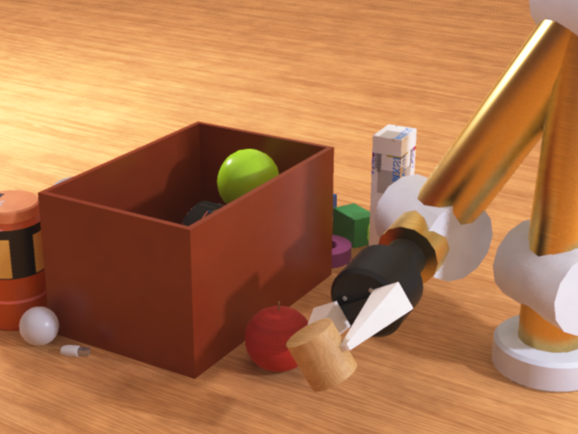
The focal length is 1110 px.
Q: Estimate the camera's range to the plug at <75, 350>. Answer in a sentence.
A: It's roughly 1.203 m from the lens.
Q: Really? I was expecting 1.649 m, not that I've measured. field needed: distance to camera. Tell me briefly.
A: Depth: 1.203 m.
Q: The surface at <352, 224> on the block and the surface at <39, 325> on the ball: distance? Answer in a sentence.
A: I'd say 0.455 m.
